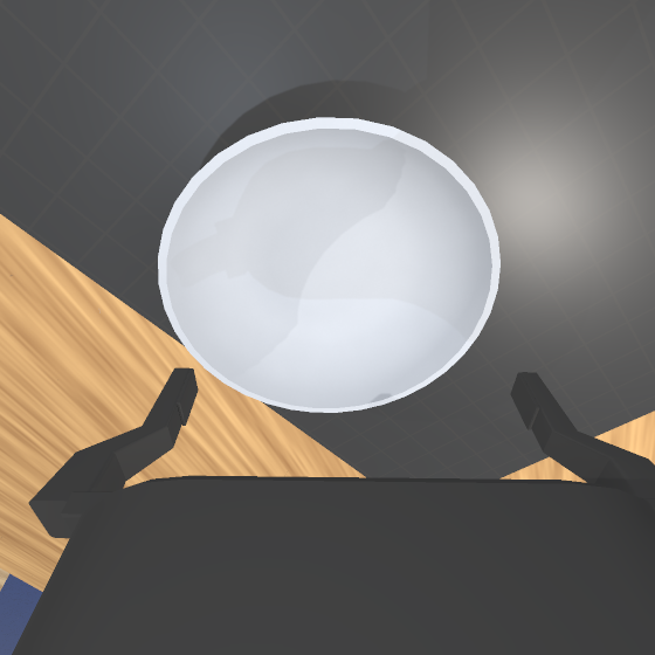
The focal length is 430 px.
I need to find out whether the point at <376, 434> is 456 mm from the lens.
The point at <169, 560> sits 66 mm from the camera.
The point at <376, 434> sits 258 mm from the camera.
